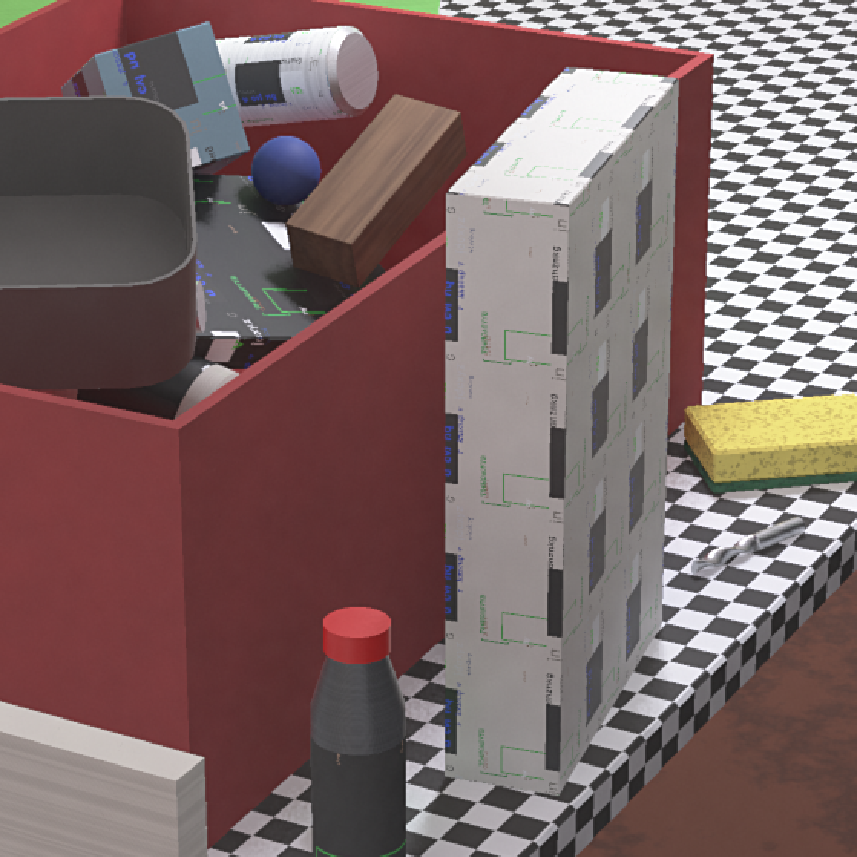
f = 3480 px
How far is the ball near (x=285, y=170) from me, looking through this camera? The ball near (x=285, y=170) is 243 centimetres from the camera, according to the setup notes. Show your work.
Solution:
Distance = 243.0 cm (your figure)
There's nothing to calculate: the depth is 243.0 cm.
